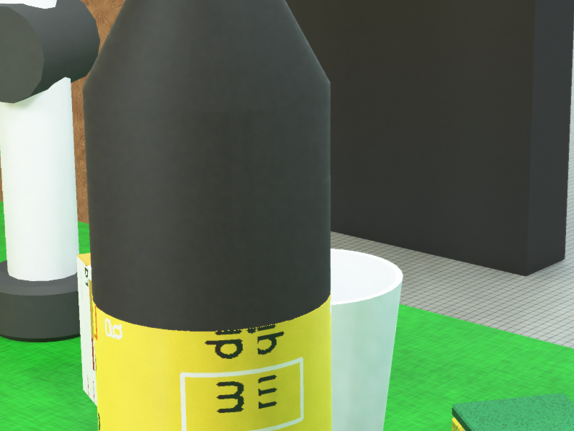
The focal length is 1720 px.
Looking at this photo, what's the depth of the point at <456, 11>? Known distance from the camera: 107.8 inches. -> 107.8 inches
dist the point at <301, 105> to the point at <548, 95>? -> 89.5 inches
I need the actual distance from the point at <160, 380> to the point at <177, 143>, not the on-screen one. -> 2.8 inches
